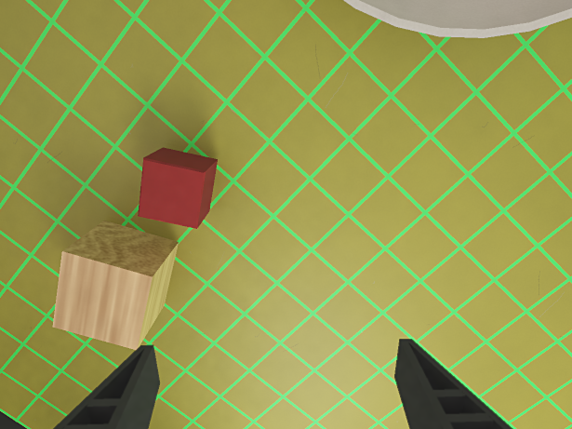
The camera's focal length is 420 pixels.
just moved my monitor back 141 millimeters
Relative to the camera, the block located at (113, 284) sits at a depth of 216 millimeters.
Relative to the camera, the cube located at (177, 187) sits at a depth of 213 millimeters.
